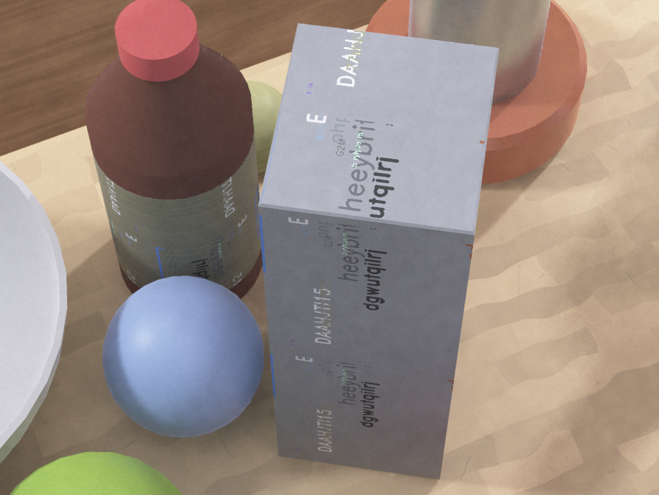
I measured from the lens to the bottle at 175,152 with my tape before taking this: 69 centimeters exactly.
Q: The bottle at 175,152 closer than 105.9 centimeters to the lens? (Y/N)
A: Y
